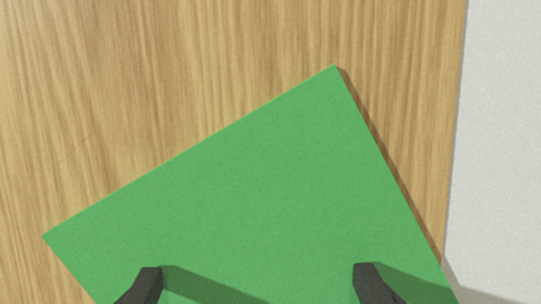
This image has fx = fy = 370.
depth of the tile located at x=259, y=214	4.3 inches.
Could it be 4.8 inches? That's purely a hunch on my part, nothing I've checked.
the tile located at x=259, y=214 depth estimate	4.3 inches.
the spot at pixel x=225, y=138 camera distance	4 inches.
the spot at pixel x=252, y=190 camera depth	4.2 inches.
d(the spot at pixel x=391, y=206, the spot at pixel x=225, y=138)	2 inches.
